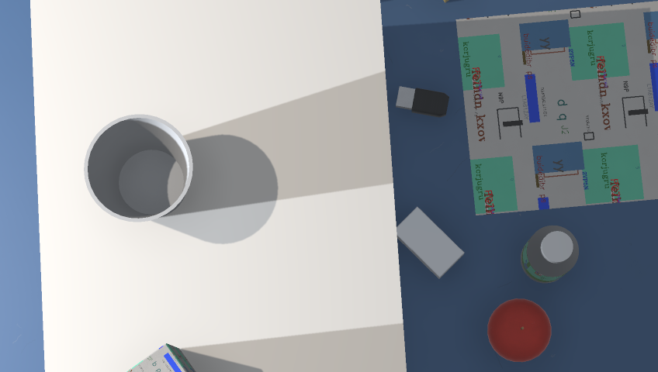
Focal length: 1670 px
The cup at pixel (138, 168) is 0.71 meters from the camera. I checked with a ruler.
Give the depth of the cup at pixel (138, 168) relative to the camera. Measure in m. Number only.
0.71
